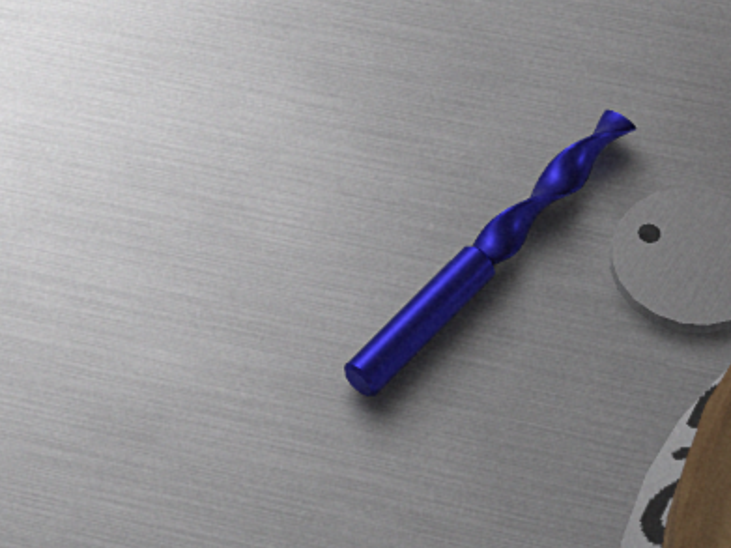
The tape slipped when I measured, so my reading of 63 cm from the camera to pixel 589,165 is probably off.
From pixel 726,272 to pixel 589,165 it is 3.1 cm.
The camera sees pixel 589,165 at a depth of 35.8 cm.
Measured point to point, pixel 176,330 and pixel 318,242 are 3 cm apart.
